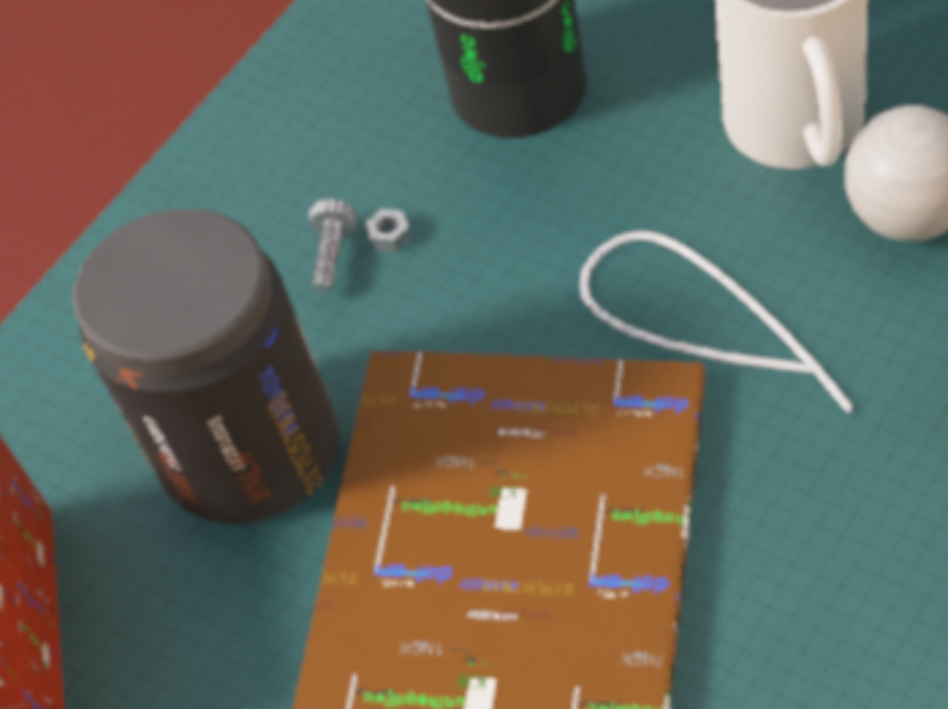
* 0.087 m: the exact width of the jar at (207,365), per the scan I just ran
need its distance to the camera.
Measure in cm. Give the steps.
True size = 8.7 cm (as stated)
Edges: (121, 409), (296, 322)
Size in the image = sqrt((296 - 121)**2 + (409 - 322)**2) = 195 px
Focal length ~ 1850 px
Depth = focal length * true size / size in the image = 1850 * 8.7 / 195 = 82.5 cm
